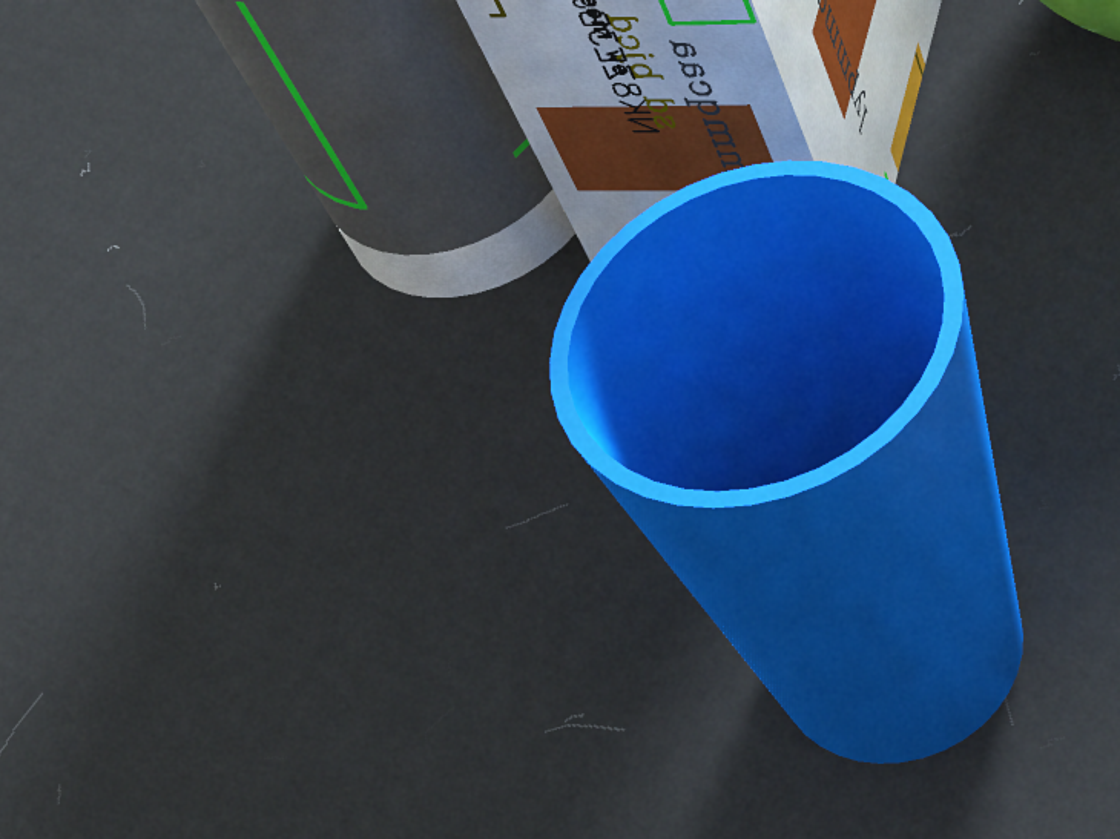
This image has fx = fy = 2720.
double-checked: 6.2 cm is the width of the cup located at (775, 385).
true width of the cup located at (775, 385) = 6.2 cm
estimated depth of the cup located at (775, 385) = 47.8 cm
